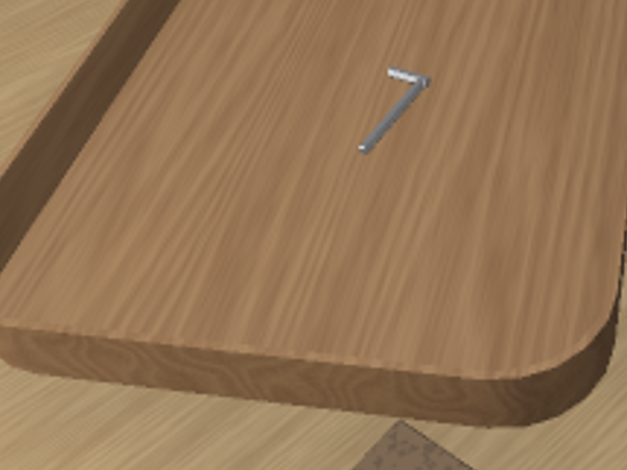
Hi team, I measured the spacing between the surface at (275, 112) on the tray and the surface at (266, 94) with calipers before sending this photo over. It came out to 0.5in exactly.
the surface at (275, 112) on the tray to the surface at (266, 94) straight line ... 0.5in.
